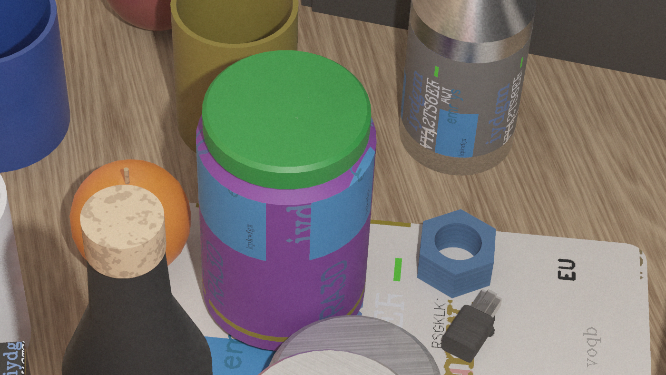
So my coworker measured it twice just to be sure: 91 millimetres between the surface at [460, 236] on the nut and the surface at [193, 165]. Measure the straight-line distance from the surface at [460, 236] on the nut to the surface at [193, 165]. 91 millimetres.
